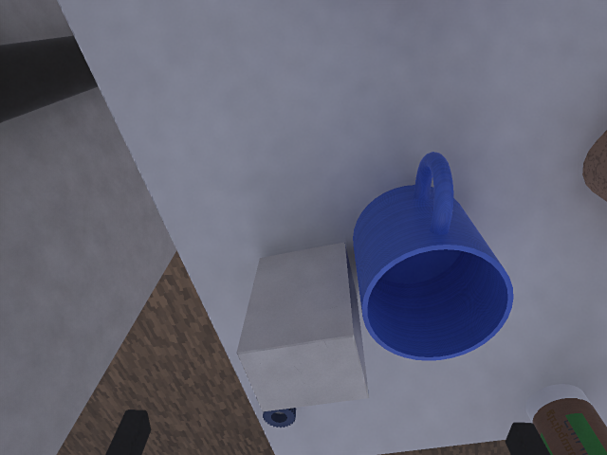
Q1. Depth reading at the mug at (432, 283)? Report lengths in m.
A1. 0.309 metres

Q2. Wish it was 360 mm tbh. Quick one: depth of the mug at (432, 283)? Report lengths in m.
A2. 0.309 metres

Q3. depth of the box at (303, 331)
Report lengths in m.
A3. 0.232 metres

